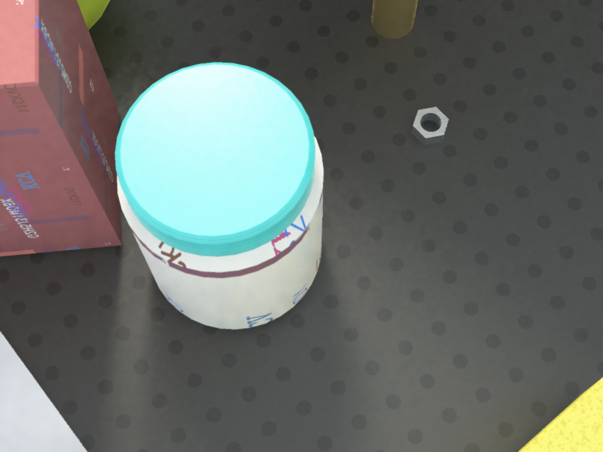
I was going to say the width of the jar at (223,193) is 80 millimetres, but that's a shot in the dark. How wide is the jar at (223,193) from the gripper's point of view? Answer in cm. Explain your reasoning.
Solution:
Distance from the camera ~ 32.1 cm
Endpoints: (120, 204), (322, 187)
Apparent span = sqrt((322 - 120)**2 + (204 - 187)**2) = 203 px
Focal length ~ 1010 px
True span = distance from the camera * apparent span / focal length = 32.1 * 203 / 1010 = 6.5 cm
